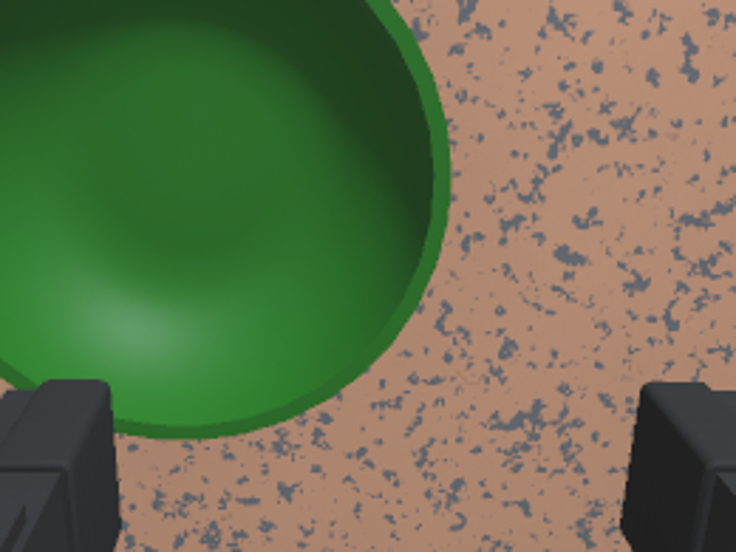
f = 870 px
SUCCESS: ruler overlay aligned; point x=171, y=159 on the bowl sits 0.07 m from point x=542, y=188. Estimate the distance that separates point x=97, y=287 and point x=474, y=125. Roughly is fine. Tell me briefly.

It comes to 0.08 m.

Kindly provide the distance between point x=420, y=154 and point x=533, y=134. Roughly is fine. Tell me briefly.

It comes to 0.03 m.

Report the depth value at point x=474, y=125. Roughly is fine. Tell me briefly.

The camera is 0.16 m from point x=474, y=125.

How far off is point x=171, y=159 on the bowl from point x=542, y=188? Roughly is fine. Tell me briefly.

I get 0.07 m.

